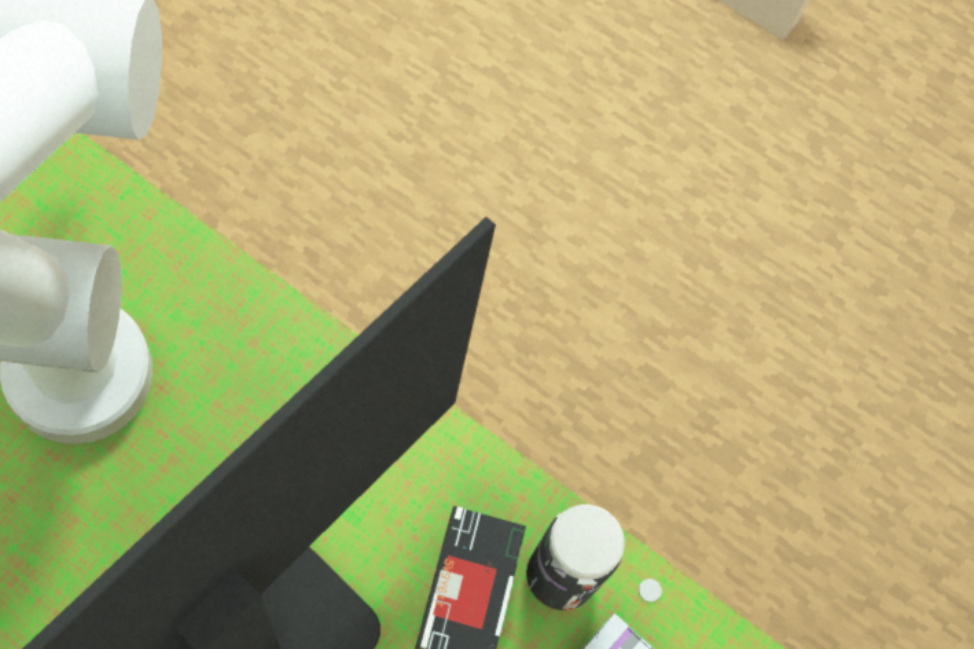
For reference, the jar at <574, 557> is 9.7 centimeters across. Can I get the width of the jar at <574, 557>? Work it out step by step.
True size = 9.7 cm (as stated)
Answer: 9.7 cm
